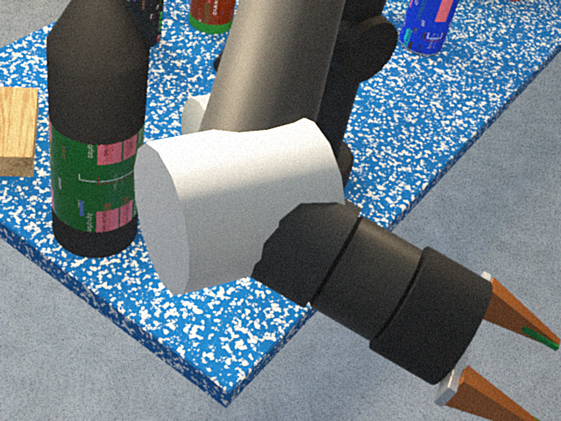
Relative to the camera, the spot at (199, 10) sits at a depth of 45.1 inches.
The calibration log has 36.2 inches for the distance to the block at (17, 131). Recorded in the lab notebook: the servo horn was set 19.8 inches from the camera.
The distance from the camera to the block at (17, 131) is 36.2 inches.
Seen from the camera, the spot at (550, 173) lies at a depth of 91.7 inches.
